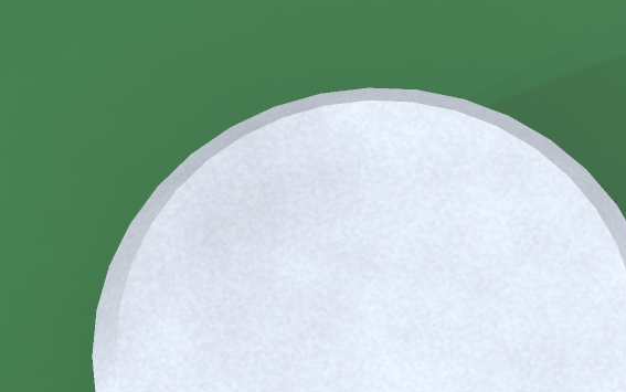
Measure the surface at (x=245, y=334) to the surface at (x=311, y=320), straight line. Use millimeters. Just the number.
10
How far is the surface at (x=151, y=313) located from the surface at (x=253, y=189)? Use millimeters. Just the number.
25
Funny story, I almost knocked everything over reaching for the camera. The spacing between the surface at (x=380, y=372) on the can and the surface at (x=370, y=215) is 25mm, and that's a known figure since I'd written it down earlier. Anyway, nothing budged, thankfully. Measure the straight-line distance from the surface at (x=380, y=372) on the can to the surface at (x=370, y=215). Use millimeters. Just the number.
25
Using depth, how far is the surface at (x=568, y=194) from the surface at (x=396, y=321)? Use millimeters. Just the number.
32
